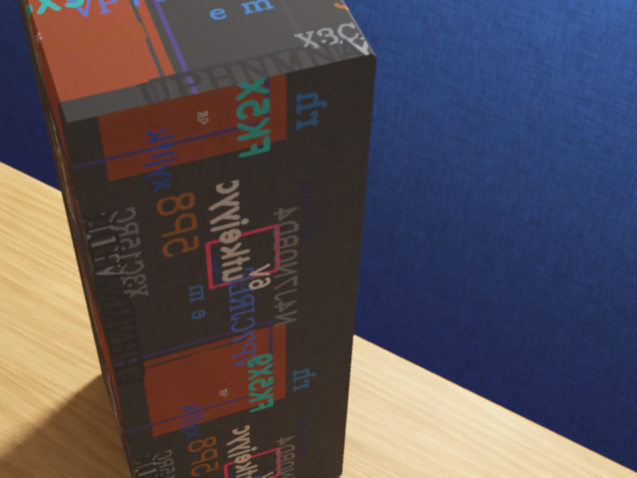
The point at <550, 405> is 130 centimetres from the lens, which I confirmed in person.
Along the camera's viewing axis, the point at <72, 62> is 32.8 centimetres out.
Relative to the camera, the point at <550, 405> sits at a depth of 130 centimetres.
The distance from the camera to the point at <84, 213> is 34 centimetres.
